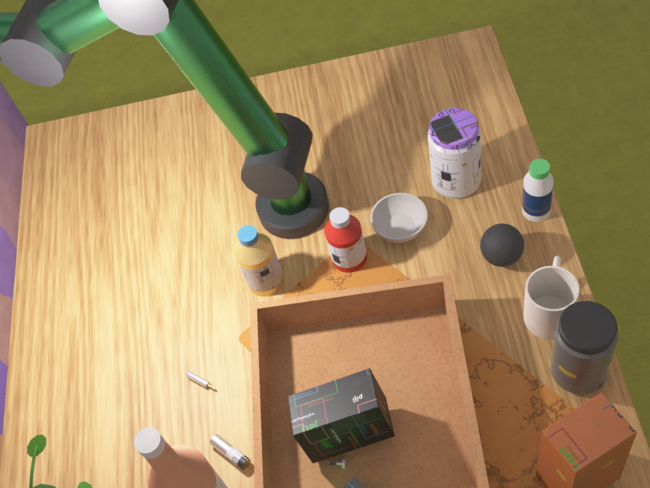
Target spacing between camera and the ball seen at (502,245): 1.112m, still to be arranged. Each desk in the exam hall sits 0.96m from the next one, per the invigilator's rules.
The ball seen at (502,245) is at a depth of 1.305m.
